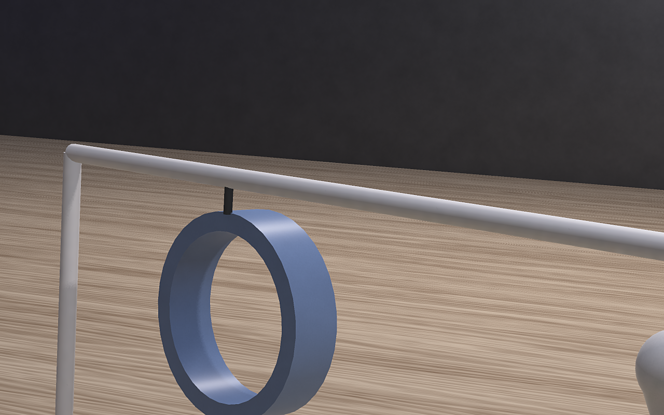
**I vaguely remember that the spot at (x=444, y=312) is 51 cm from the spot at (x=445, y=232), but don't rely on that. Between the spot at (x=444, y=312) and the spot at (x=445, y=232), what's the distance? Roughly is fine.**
72 cm

